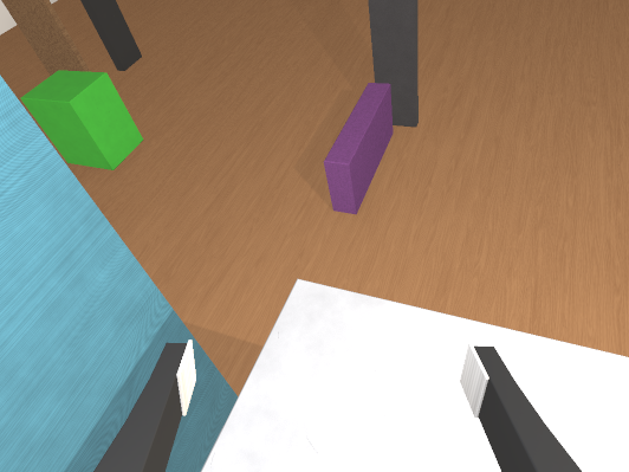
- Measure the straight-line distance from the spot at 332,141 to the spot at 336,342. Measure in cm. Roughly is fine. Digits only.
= 171
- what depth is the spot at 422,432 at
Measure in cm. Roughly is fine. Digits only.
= 46
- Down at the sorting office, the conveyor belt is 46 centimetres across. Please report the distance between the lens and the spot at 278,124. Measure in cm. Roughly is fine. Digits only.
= 233
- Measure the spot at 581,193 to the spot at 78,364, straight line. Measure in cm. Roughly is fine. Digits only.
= 171
